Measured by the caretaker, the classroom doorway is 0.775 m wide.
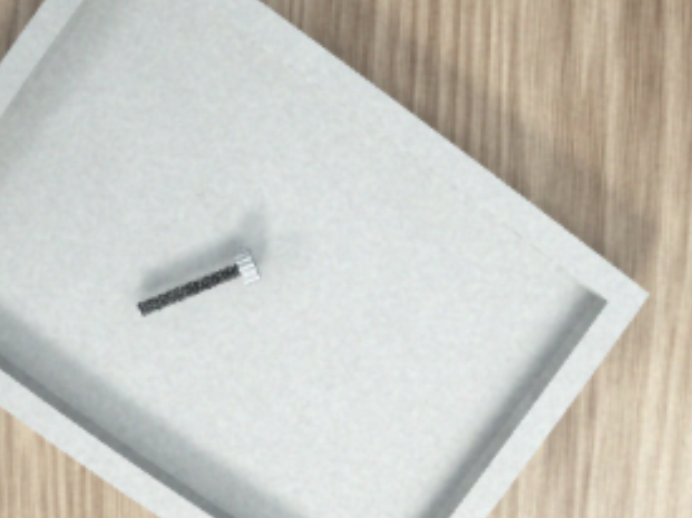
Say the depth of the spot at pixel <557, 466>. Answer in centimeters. Roughly 27.9 cm.
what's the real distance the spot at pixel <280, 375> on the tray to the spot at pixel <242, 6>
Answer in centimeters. Roughly 9.4 cm.
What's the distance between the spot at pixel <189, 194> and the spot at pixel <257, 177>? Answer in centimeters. Roughly 1.8 cm.
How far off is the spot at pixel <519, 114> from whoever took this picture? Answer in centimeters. Roughly 27 cm.
